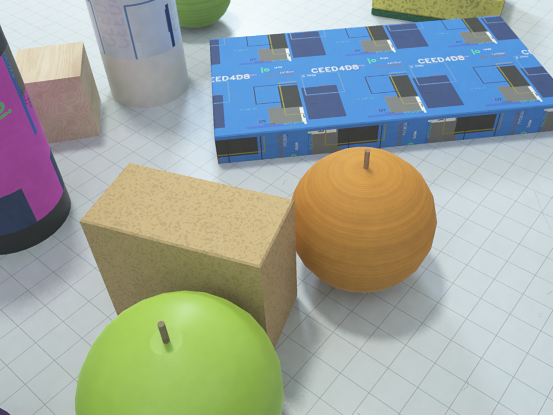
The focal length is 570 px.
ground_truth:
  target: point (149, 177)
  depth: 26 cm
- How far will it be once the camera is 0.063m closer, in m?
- 0.197m
